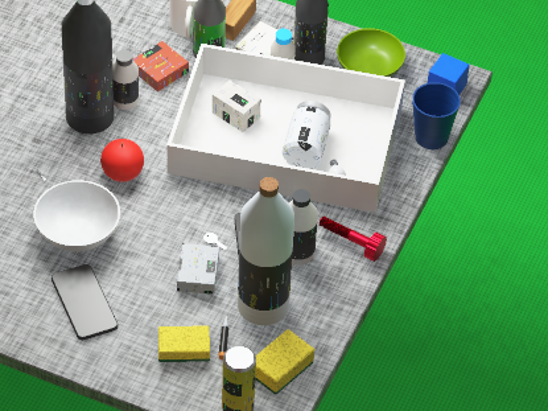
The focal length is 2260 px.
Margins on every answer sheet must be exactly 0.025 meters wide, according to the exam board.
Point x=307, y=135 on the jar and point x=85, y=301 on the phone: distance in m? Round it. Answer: 0.5 meters
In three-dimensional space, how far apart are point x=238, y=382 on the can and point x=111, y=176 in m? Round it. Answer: 0.6 meters
